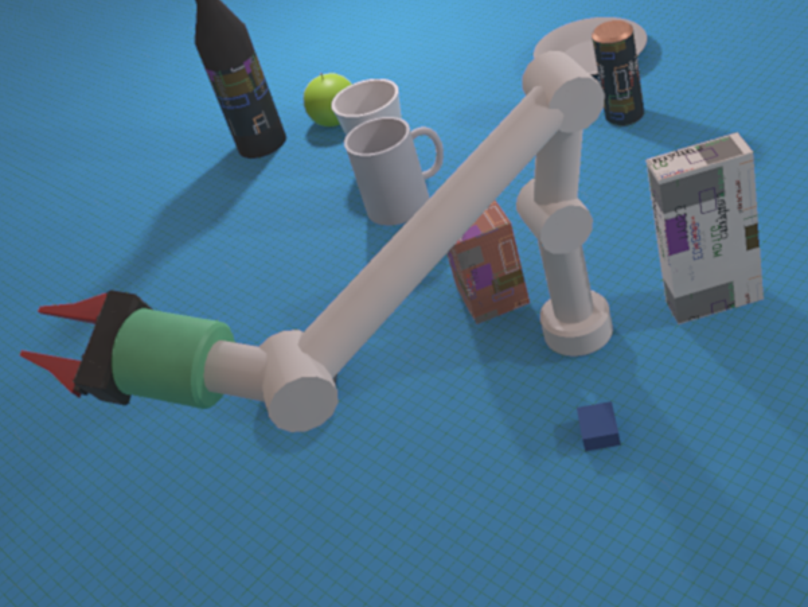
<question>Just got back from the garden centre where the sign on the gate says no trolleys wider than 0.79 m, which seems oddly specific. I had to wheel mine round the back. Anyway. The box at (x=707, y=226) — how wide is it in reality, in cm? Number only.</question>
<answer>10</answer>
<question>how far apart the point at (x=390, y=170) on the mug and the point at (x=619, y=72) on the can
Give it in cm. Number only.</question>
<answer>32</answer>
